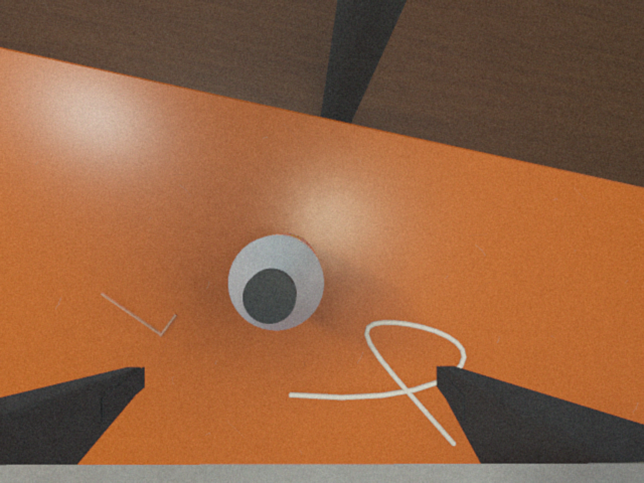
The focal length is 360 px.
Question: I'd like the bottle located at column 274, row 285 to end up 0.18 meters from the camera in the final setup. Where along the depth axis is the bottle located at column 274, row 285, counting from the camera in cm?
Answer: 20

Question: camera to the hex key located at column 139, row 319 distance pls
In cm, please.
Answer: 35.7

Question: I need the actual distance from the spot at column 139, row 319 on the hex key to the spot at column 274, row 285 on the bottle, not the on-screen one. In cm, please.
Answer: 22.6

